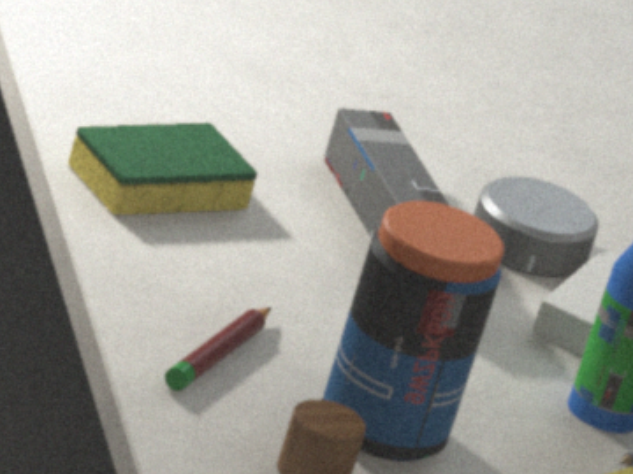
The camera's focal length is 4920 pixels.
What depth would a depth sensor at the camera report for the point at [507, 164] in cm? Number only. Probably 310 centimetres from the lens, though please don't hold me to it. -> 352
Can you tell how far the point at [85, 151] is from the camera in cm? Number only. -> 331
